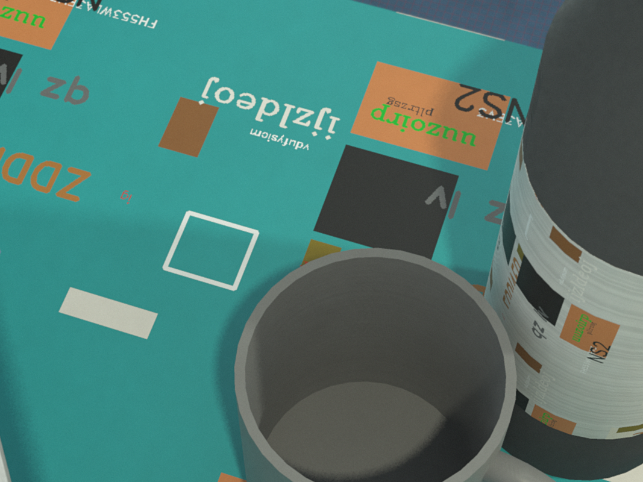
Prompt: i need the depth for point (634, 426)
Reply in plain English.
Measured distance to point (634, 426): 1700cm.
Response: I think there's been a mix-up: it looks like 44cm, not 1700cm.

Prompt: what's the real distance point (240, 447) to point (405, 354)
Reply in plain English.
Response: Somewhere around 6.8cm.

